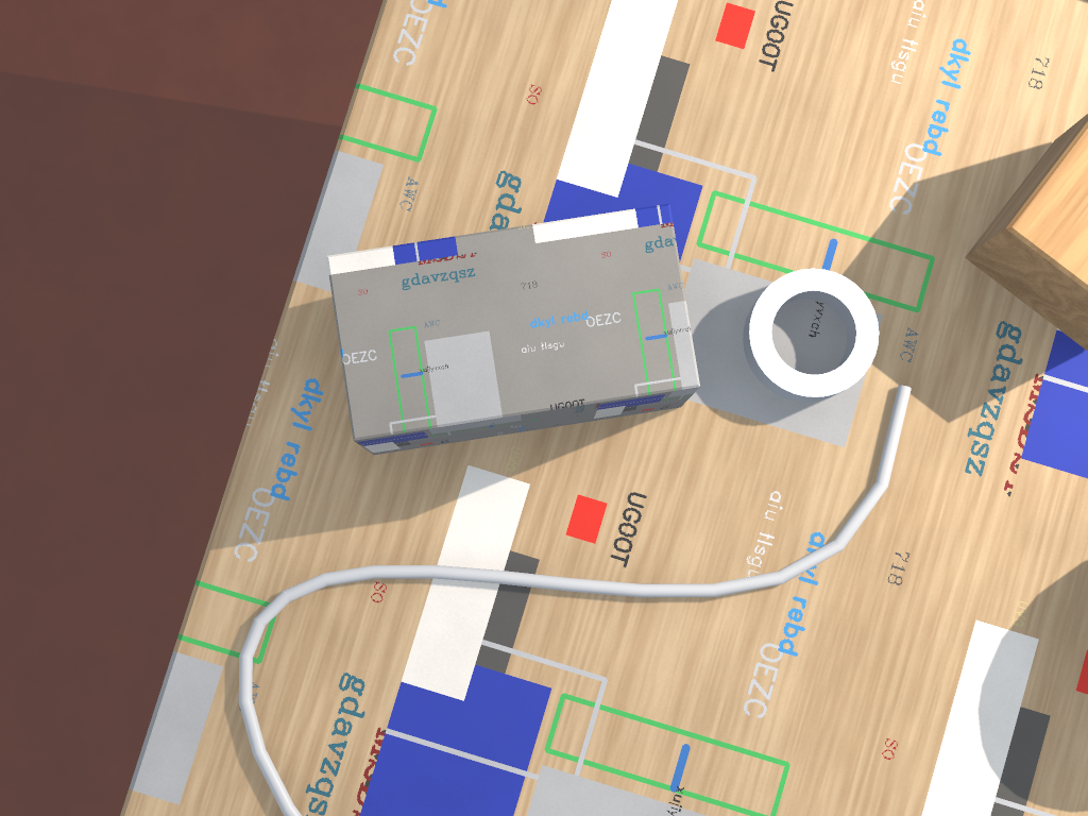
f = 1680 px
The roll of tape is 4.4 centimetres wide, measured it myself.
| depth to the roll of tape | 54.3 centimetres |
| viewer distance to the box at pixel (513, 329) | 49 centimetres |
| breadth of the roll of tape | 4.4 centimetres |
